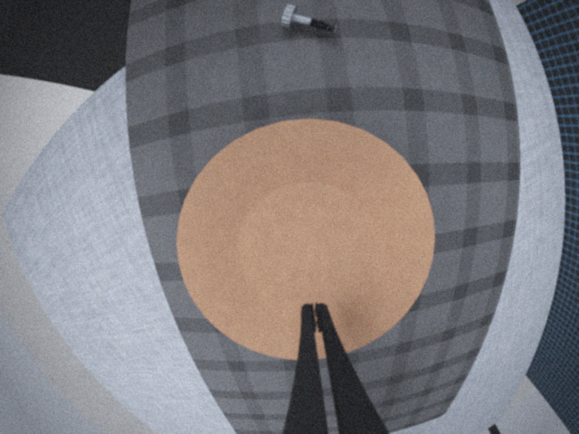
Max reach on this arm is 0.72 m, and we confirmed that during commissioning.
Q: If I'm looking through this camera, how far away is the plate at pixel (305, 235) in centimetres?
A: 17.1
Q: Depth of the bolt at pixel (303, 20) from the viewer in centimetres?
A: 12.4
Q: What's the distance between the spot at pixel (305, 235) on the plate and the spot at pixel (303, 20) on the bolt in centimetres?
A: 15.3
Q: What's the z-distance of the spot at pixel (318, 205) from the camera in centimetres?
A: 16.5
